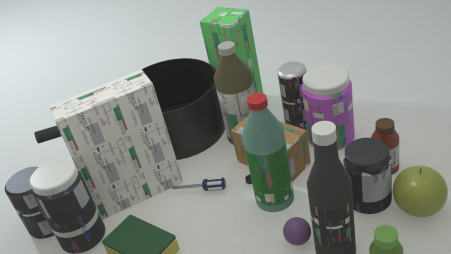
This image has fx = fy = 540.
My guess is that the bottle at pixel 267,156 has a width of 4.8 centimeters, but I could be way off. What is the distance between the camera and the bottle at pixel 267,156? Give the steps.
Physical span ≈ 6.4 cm
Edges: (246, 156), (286, 148)
Span in pixels = √((286 - 246)² + (156 - 148)²) = 41 px
Distance = focal length · physical span / span in pixels = 540 · 6.4 / 41 = 84.3 cm
